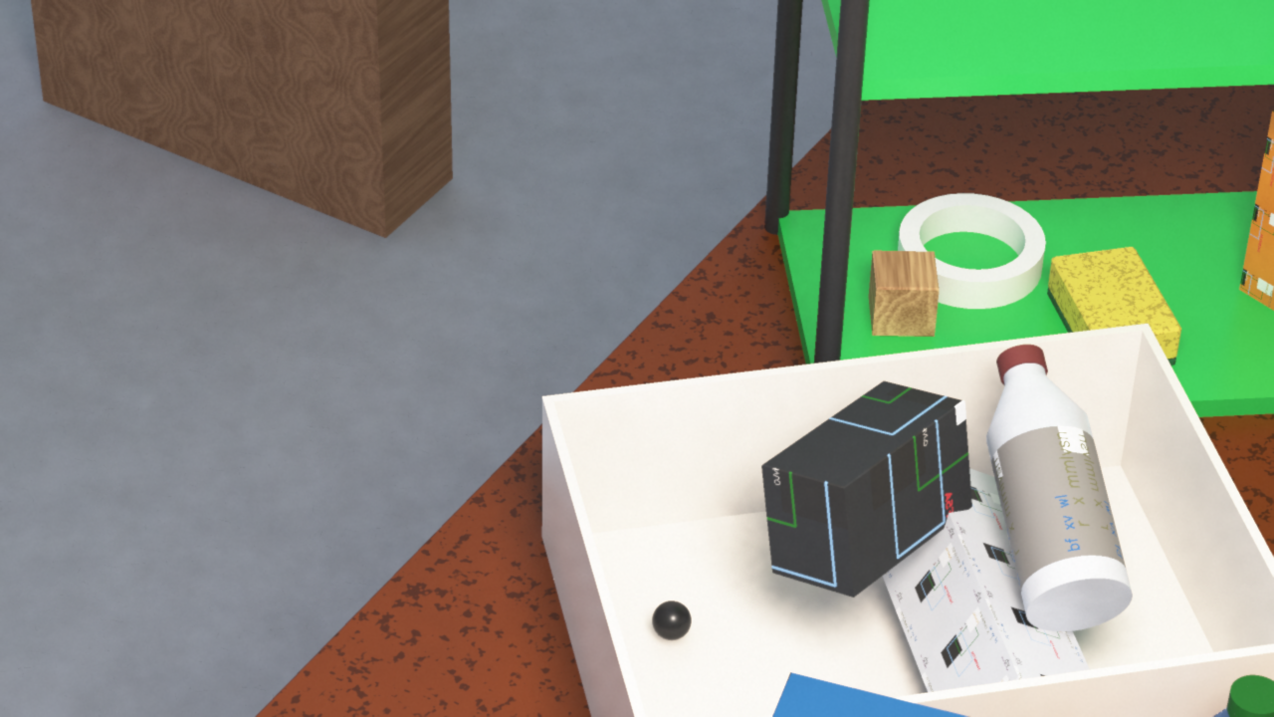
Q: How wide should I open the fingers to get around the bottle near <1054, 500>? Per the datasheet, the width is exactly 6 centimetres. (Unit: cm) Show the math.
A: Physical span = 6.0 cm, as given
So the width is 6.0 cm.
